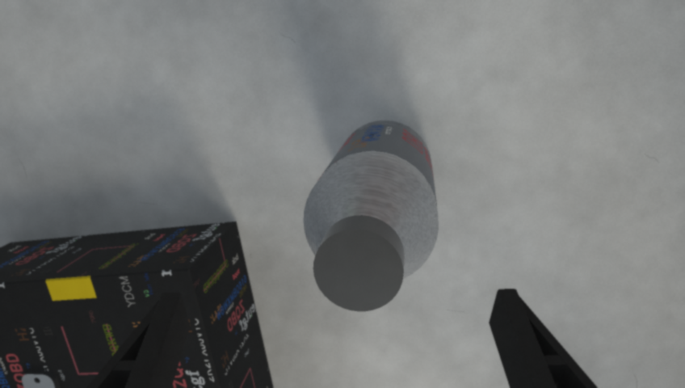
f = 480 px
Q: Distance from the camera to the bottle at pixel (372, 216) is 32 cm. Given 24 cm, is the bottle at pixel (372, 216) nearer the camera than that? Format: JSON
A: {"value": false}
